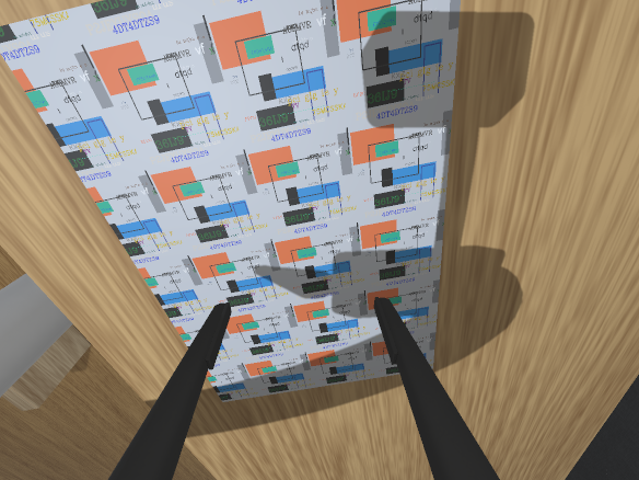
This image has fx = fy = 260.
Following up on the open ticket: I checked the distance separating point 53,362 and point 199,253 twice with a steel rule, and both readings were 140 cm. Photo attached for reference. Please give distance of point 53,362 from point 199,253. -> 140 cm
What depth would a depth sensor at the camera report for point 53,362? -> 99.9 cm
